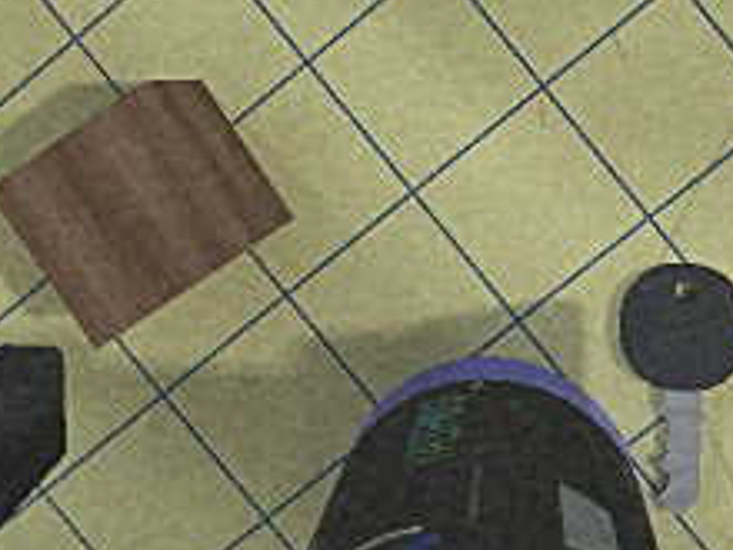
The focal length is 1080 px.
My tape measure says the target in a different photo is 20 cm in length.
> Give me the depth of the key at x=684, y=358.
19.6 cm
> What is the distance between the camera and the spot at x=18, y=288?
21.4 cm
